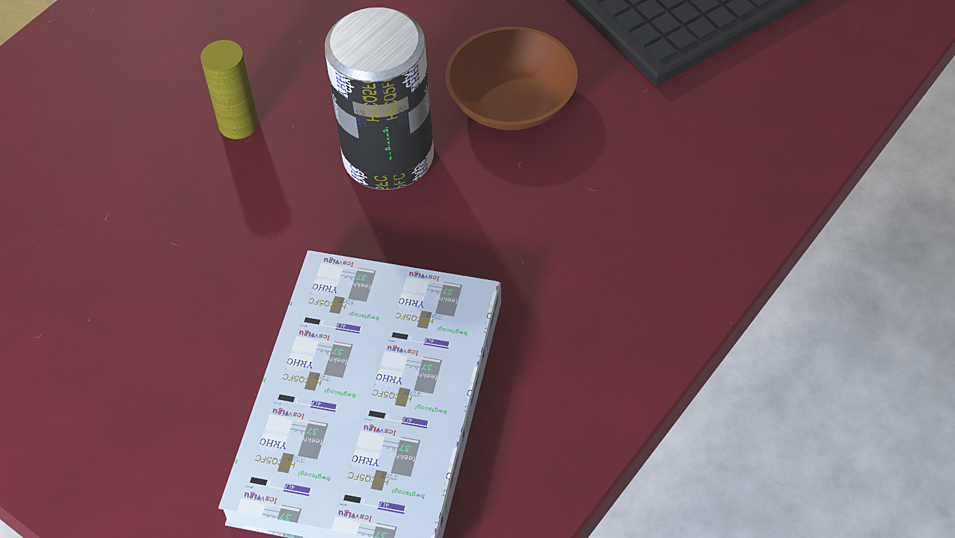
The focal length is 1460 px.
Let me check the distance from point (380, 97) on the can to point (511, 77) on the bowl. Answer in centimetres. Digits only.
16.7

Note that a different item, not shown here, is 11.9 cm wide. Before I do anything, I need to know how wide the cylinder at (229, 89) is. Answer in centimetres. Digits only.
2.8

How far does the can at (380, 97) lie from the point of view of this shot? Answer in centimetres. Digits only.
95.6

